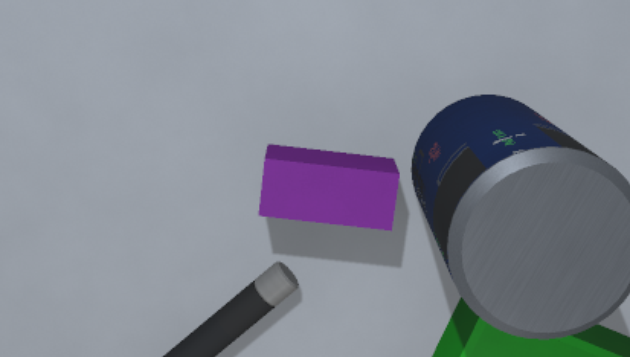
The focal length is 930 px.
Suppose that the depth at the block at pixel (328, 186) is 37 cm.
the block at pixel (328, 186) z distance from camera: 37 cm.
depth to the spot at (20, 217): 40.2 cm.
